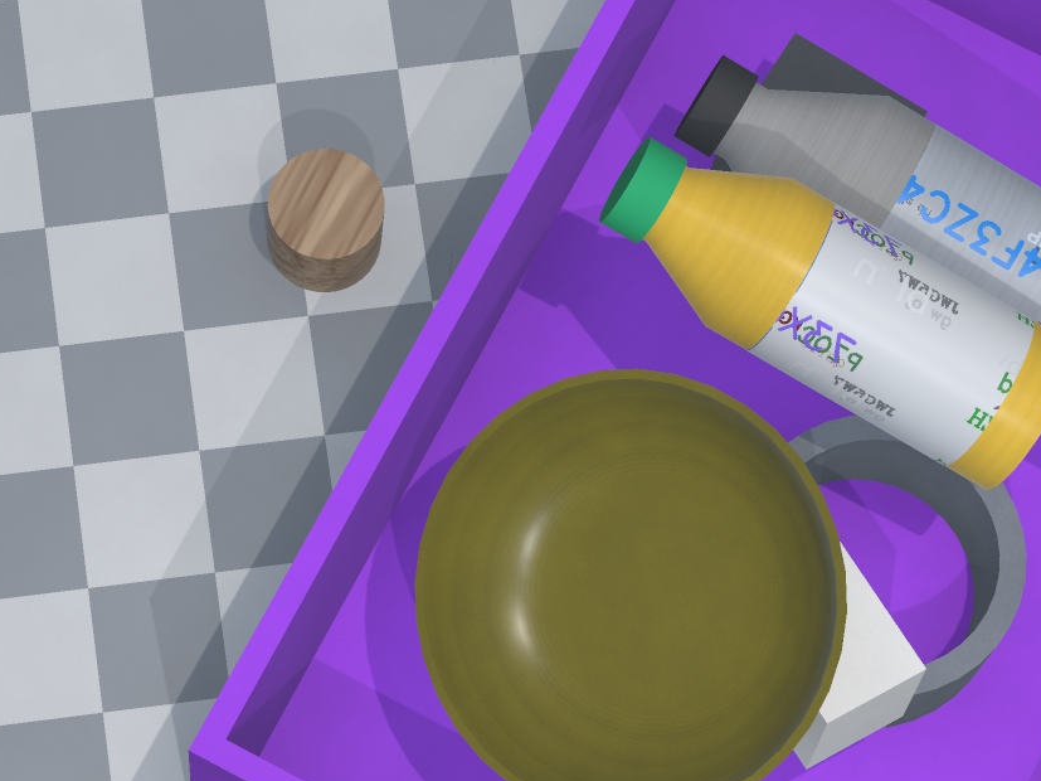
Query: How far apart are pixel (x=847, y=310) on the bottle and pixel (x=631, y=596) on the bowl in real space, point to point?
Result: 0.11 m.
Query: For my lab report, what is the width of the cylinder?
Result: 0.04 m.
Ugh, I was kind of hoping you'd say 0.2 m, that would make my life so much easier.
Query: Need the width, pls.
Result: 0.04 m.
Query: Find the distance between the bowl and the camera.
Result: 1.26 m.
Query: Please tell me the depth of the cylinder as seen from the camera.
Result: 1.35 m.
